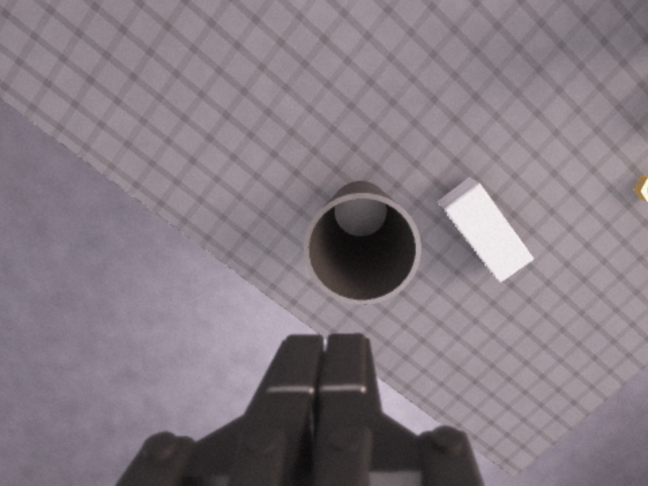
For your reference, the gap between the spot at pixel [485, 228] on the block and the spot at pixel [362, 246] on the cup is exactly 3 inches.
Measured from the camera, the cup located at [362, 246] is 10.6 inches away.
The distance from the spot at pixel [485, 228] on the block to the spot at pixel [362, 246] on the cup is 3 inches.
